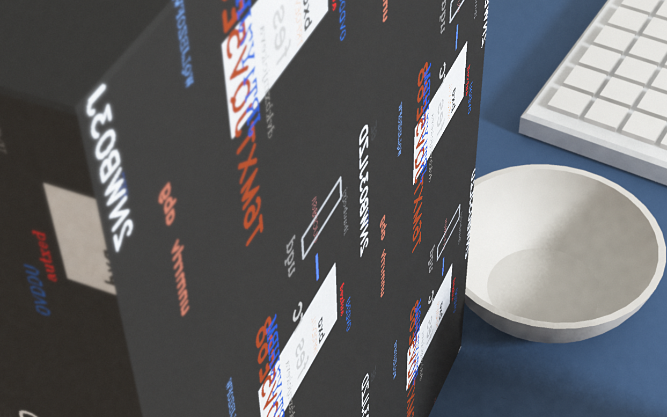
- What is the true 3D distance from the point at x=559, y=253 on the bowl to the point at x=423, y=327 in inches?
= 5.2
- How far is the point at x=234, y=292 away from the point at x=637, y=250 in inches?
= 12.1
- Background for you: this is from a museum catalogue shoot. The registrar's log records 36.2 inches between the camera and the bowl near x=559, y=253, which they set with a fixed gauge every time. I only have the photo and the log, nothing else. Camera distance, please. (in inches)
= 36.2
